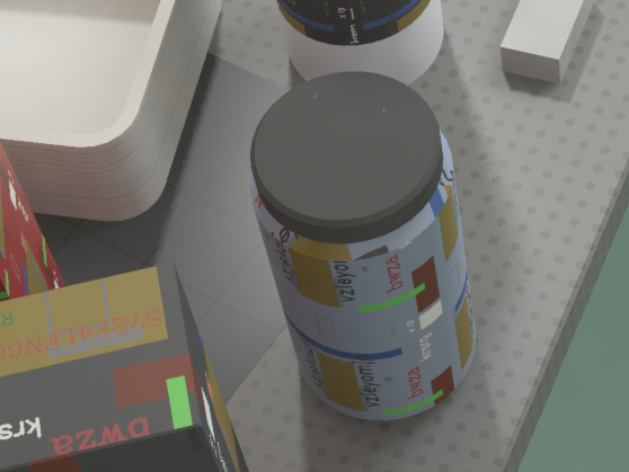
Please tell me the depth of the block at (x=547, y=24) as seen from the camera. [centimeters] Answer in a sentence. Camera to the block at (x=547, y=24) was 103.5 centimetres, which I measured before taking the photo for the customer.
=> In camera coordinates, the block at (x=547, y=24) has a depth of 103.5 centimetres.
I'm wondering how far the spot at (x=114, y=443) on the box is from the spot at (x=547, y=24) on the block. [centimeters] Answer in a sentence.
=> The distance from the spot at (x=547, y=24) on the block to the spot at (x=114, y=443) on the box is 42 centimetres.
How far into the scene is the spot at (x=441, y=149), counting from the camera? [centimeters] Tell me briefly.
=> The depth of the spot at (x=441, y=149) is 82.7 centimetres.
